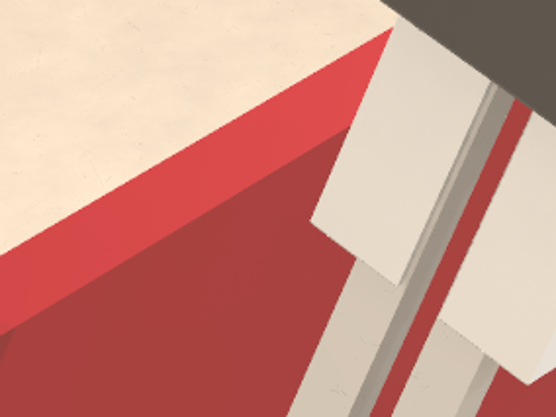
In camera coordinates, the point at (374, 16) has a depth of 116 inches.
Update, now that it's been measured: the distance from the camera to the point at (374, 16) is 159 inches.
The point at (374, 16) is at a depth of 159 inches.
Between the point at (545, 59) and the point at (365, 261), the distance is 4 inches.
